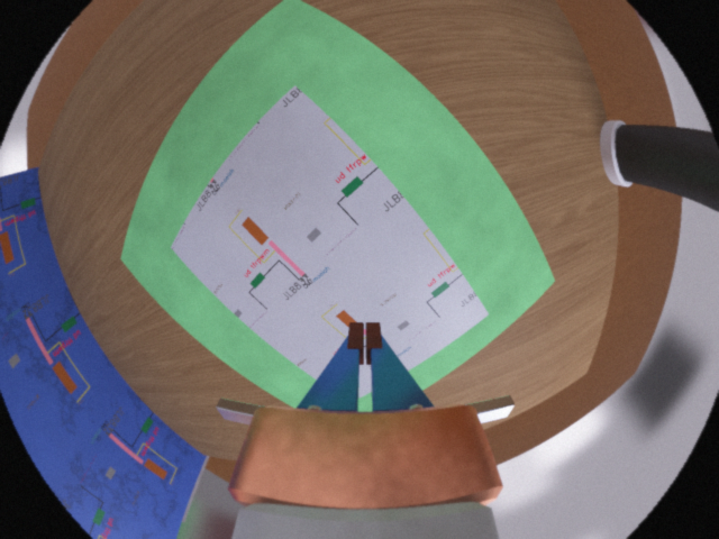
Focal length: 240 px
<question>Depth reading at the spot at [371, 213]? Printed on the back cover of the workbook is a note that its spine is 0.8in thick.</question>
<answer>About 7.6in from the camera.</answer>
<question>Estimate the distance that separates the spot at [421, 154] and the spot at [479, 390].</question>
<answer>Straight line: 12.7in.</answer>
